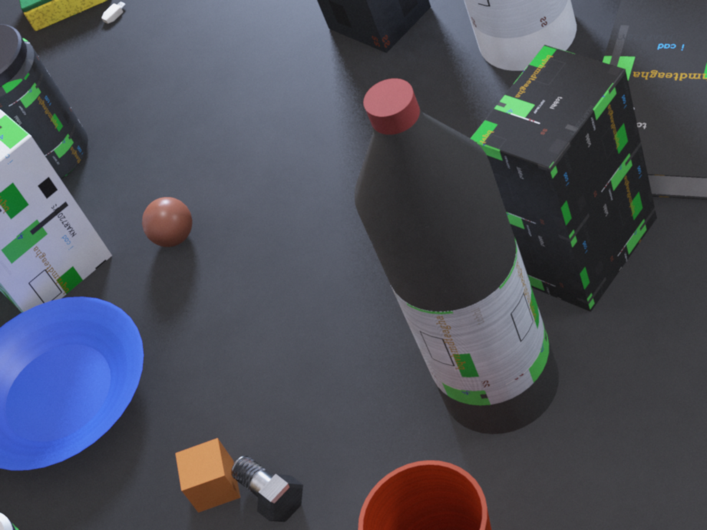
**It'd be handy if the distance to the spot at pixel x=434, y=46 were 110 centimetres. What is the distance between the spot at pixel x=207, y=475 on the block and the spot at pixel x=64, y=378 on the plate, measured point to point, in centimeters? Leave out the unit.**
19.9

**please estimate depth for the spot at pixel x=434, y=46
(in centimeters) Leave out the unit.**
133.8

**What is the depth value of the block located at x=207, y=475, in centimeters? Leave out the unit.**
108.2

